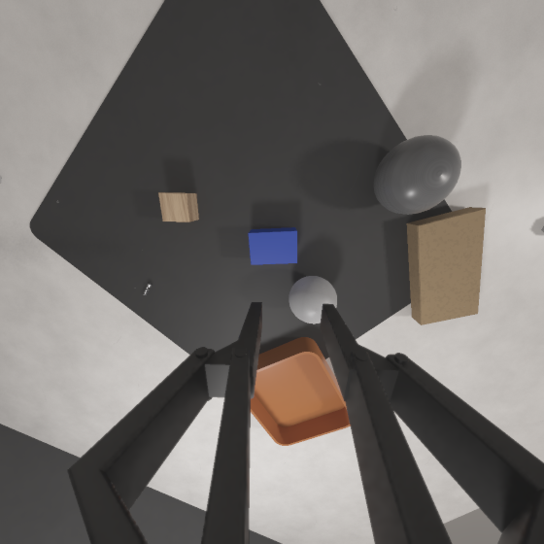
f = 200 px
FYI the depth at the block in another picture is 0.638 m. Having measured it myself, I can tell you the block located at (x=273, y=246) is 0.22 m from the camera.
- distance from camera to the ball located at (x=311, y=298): 0.213 m
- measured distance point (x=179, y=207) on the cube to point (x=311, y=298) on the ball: 0.166 m
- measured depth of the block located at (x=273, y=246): 0.22 m
